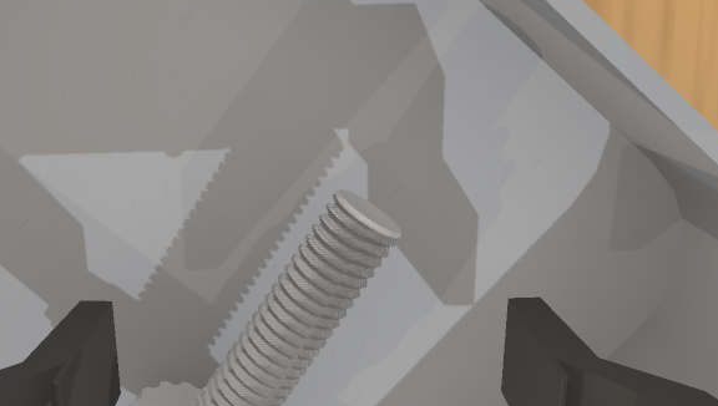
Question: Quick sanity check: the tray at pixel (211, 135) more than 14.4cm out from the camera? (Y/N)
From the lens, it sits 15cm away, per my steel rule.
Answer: Y.

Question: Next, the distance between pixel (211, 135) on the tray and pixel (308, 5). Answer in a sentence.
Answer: It comes to 3.8cm.

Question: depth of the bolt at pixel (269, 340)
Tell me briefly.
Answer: 13.7cm from the camera.

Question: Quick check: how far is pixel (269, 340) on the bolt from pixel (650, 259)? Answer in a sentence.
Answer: It comes to 9.9cm.

